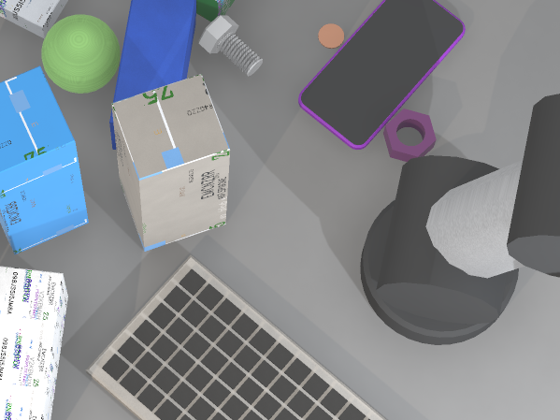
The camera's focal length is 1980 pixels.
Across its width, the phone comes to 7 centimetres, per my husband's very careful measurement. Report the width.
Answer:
7 centimetres
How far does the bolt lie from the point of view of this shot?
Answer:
166 centimetres
